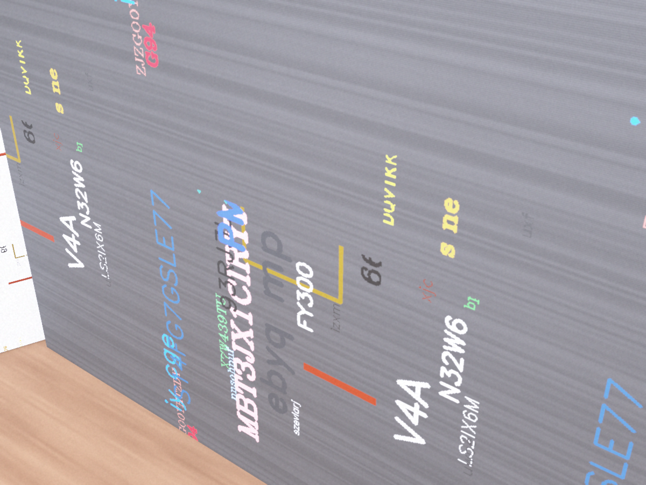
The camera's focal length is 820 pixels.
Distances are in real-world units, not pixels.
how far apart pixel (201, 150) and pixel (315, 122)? approximately 0.047 m
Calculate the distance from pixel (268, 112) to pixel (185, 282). approximately 0.079 m
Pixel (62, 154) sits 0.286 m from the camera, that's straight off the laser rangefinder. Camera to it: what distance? 0.286 m
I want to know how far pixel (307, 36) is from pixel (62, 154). approximately 0.126 m
